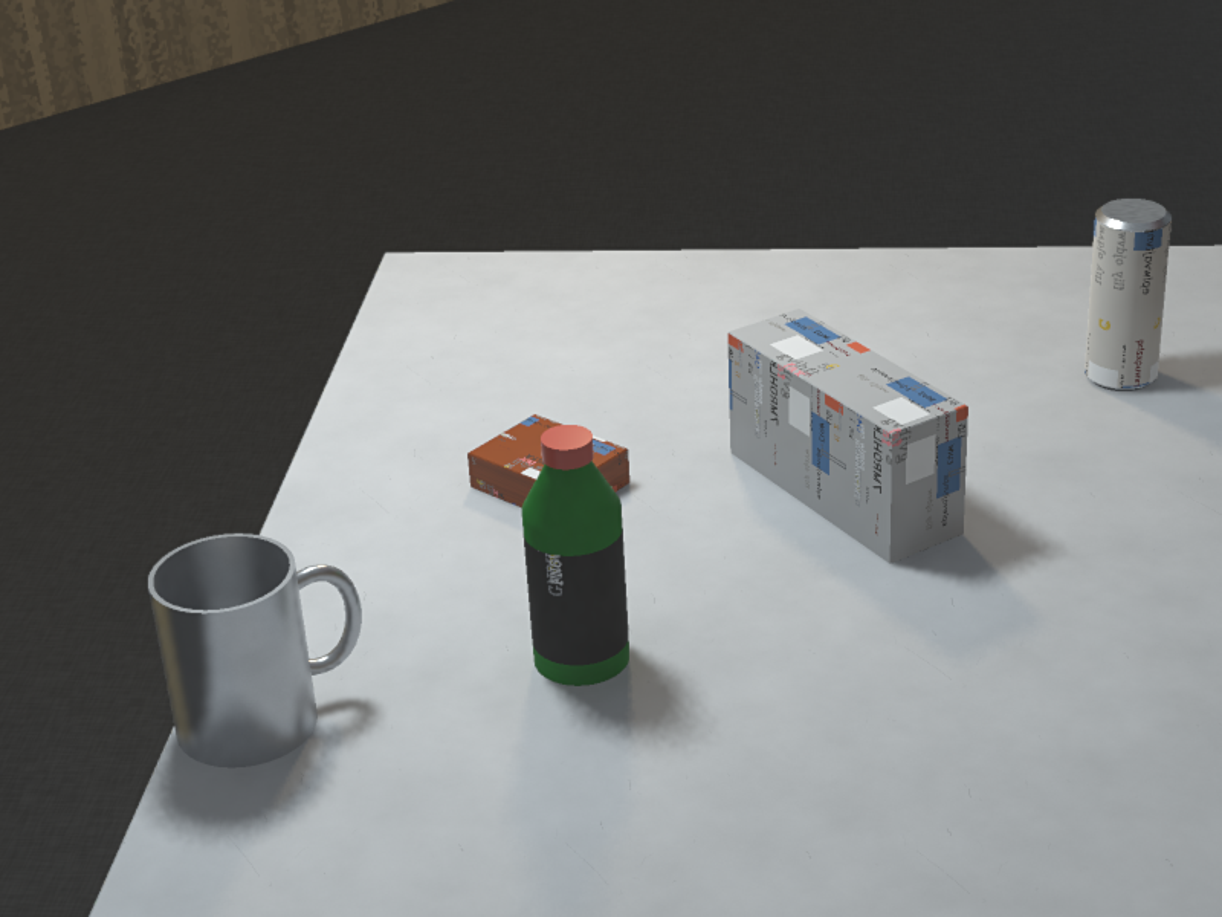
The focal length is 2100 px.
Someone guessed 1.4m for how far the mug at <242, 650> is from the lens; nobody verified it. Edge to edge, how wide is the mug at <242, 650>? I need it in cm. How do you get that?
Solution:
Distance from the camera ~ 121.5 cm
Edge pixels: (162, 664), (360, 626)
Size in pixels = sqrt((360 - 162)**2 + (664 - 626)**2) = 202 px
Actual size = distance from the camera * size in pixels / focal length = 121.5 * 202 / 2100 = 11.7 cm
